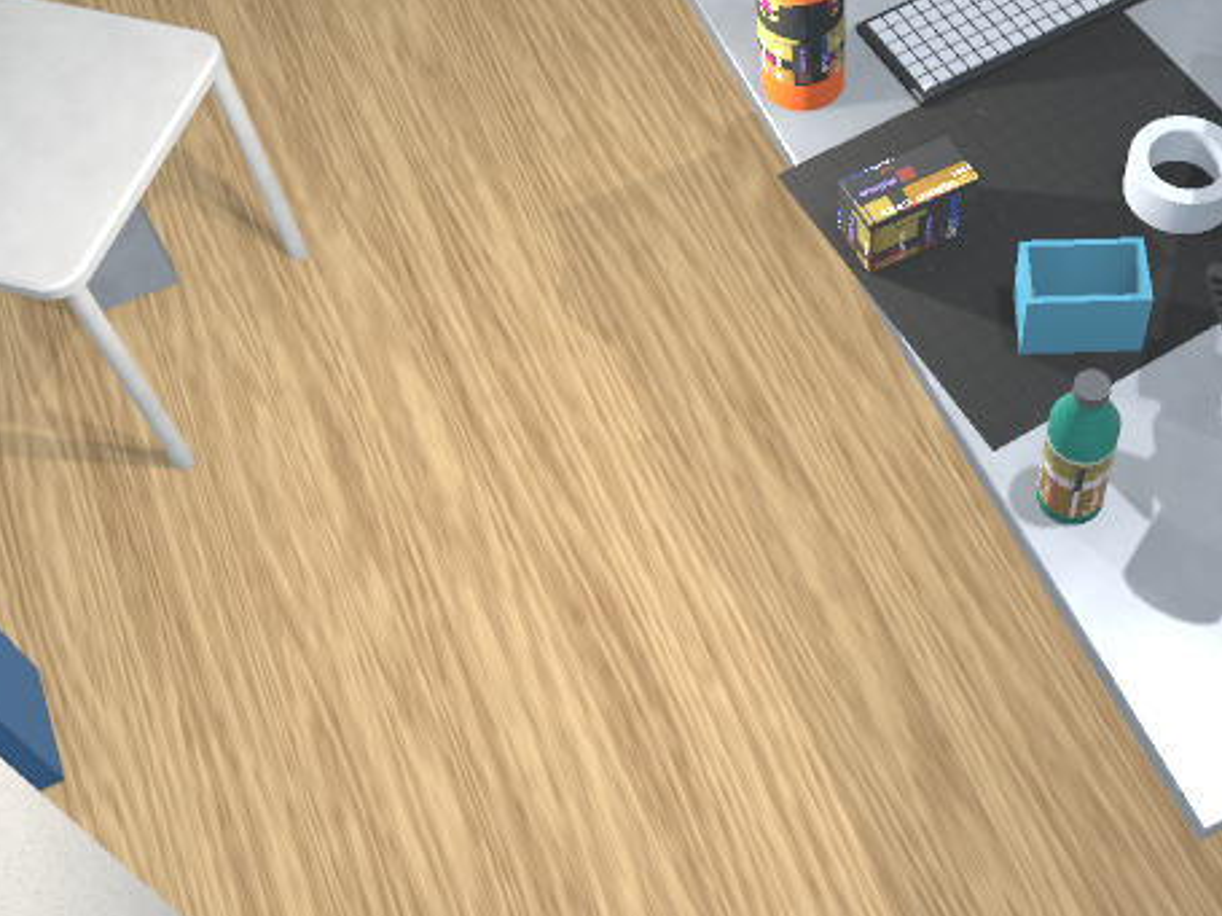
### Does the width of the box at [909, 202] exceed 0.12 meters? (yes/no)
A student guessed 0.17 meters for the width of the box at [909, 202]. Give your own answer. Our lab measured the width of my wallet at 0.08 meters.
No

